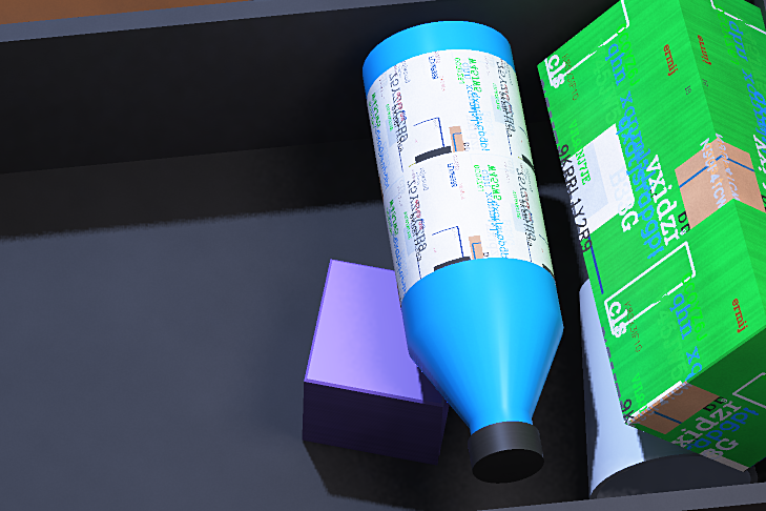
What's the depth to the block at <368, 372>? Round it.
1.8 meters.

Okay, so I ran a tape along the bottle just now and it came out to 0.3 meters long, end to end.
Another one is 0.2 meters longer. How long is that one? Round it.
0.5 meters.

